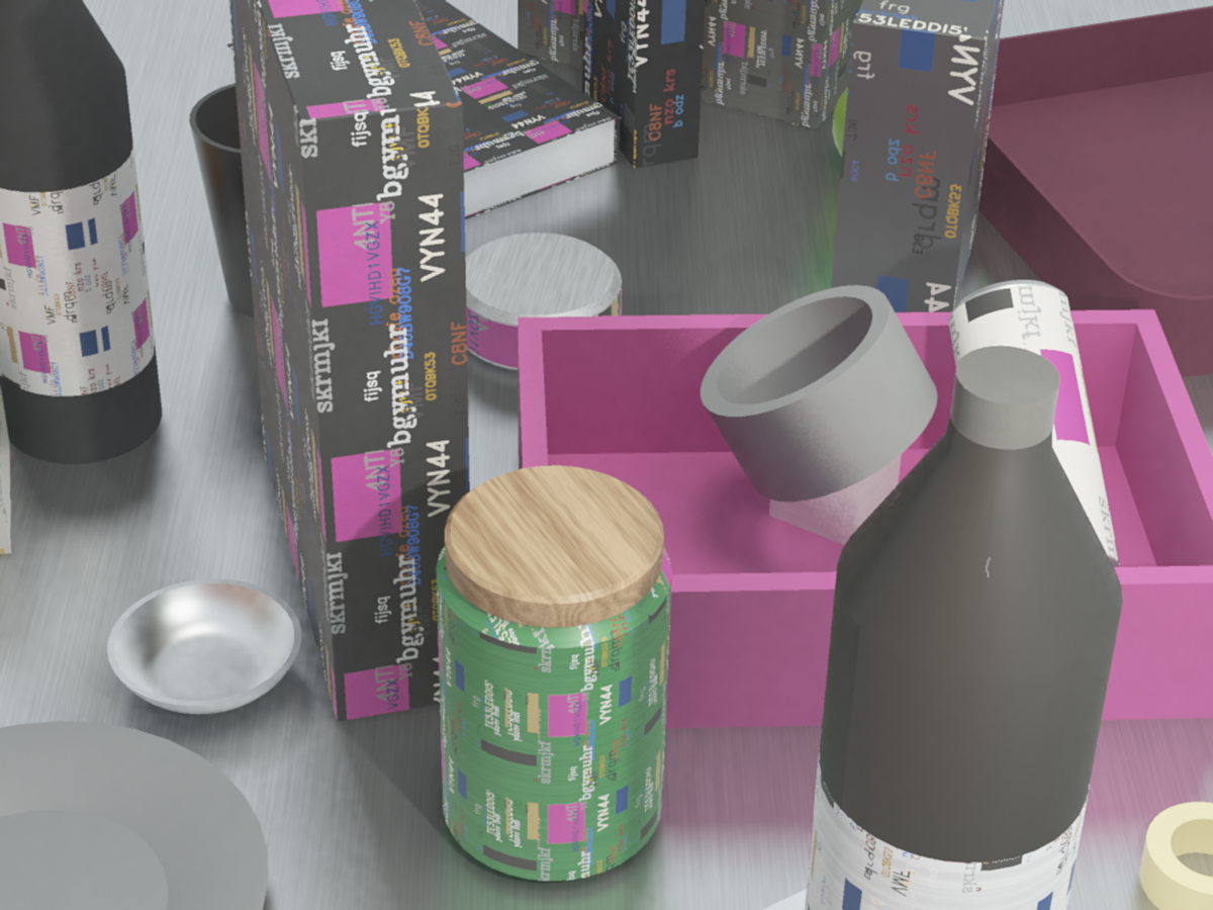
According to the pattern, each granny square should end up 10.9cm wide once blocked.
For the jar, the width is 8.5cm.
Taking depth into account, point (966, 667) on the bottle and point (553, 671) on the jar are 21.5cm apart.
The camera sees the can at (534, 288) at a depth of 126.6cm.
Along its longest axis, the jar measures 16.2cm.
